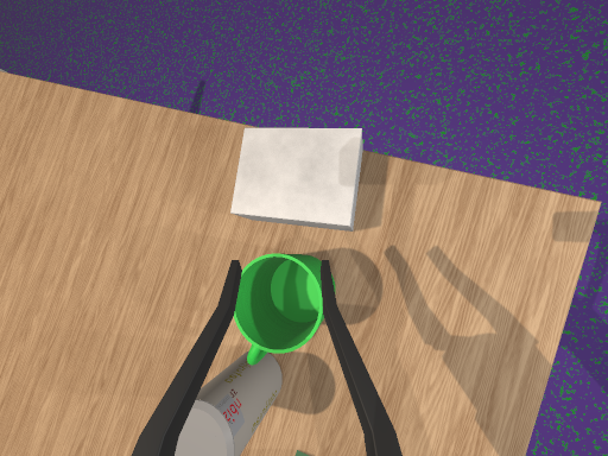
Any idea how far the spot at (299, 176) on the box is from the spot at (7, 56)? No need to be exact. I get 2.67 m.
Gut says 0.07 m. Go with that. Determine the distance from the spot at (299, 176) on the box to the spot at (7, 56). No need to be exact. Close to 2.67 m.
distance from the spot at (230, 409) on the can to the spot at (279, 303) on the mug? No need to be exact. Somewhere around 0.12 m.
